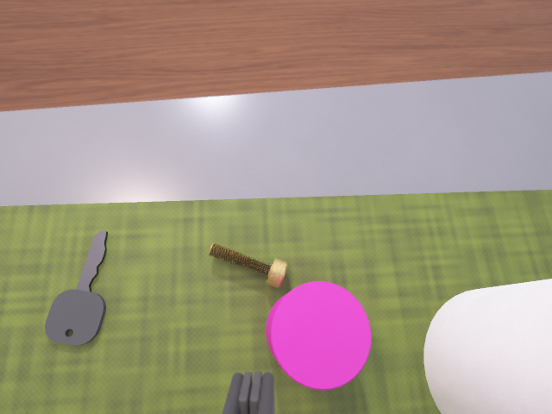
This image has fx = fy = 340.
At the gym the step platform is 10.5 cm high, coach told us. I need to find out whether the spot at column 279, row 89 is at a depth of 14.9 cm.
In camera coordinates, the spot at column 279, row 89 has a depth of 117 cm.
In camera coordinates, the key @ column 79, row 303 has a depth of 17.9 cm.
